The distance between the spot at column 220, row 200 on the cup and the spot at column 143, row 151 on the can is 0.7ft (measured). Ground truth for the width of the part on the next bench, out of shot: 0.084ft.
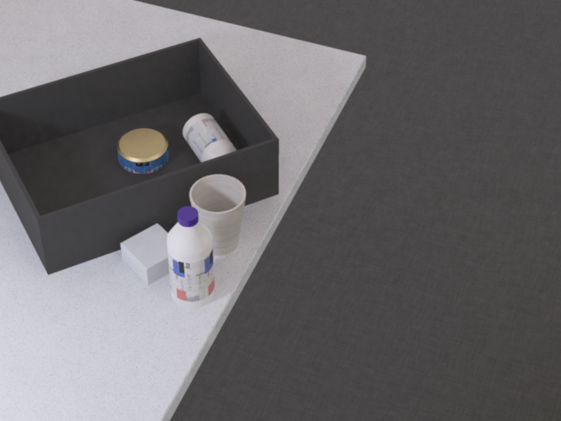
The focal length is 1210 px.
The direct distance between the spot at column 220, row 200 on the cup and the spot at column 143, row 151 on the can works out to 0.7ft.
